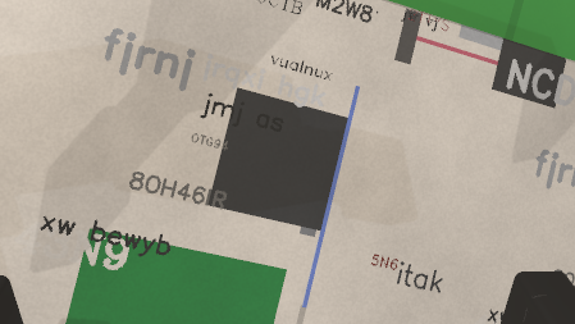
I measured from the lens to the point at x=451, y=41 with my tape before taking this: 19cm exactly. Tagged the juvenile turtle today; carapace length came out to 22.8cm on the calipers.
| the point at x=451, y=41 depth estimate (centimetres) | 19 |
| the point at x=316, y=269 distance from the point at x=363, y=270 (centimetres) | 1.7 |
